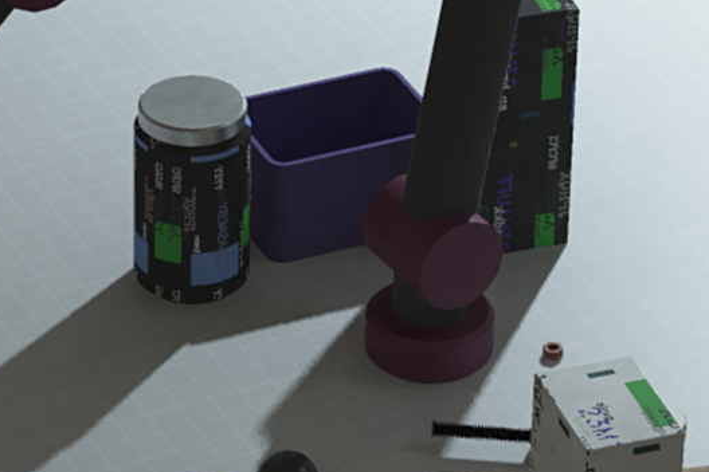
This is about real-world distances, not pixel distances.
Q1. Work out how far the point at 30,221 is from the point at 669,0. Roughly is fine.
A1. about 2 feet

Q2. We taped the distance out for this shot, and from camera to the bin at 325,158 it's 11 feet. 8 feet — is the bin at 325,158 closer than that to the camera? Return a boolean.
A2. false

